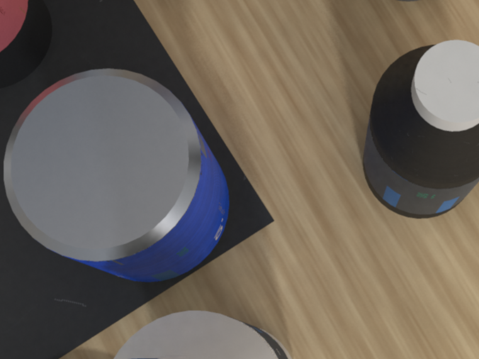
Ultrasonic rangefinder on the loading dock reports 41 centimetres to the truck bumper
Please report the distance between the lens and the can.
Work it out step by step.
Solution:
Physical size ≈ 7.3 cm
Endpoints: (86, 264), (154, 80)
Apparent size = √((154 - 86)² + (264 - 80)²) = 196 px
Focal length ≈ 940 px
Distance from the camera = focal length × physical size / apparent size = 940 × 7.3 / 196 = 35.0 cm
